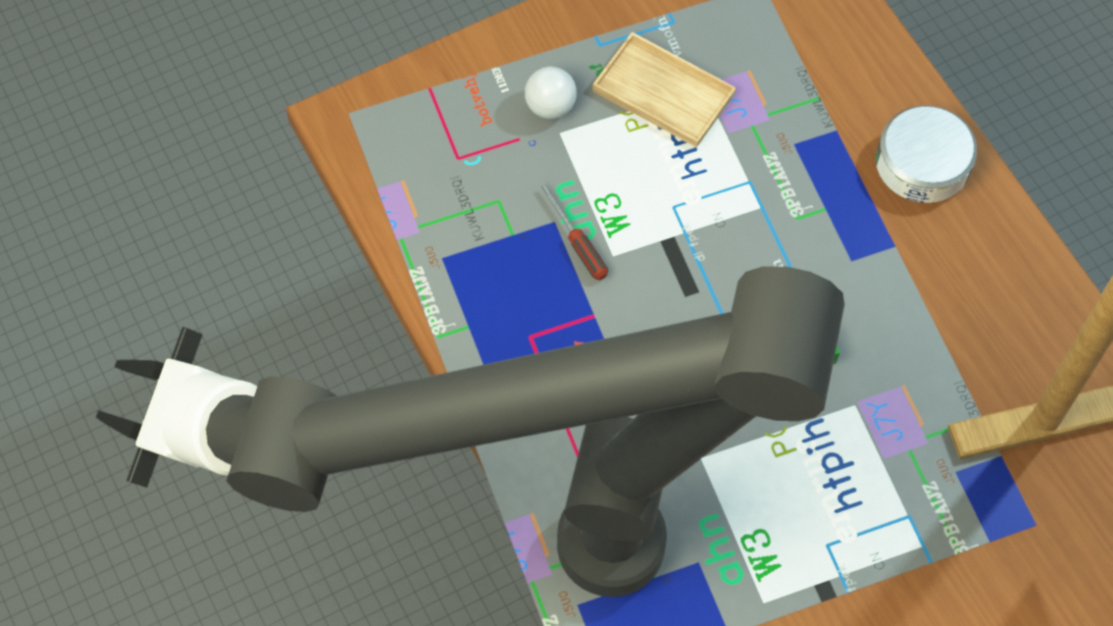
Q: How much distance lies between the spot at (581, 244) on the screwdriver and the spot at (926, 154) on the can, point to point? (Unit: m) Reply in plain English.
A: 0.31 meters
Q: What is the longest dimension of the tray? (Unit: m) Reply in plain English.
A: 0.11 meters.
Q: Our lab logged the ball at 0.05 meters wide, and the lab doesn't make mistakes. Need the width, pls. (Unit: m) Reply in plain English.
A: 0.05 meters wide.
